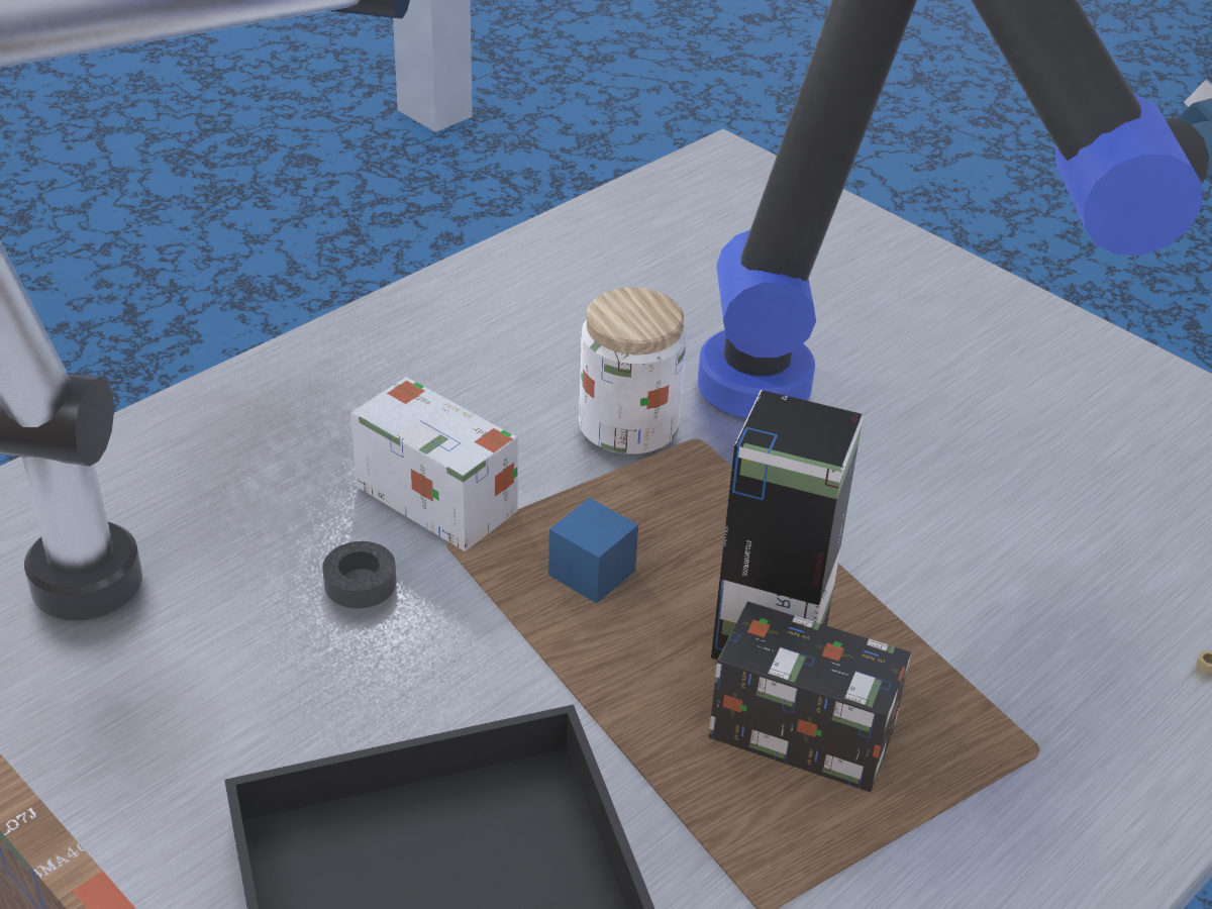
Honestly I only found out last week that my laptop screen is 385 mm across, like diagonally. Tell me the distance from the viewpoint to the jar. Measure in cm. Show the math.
Physical size ≈ 8.6 cm
Edges: (581, 367), (682, 373)
Size in the image = √((682 − 581)² + (373 − 367)²) = 101 px
Focal length ≈ 1650 px
Distance from the camera = focal length × physical size ÷ size in the image = 1650 × 8.6 ÷ 101 = 140.5 cm
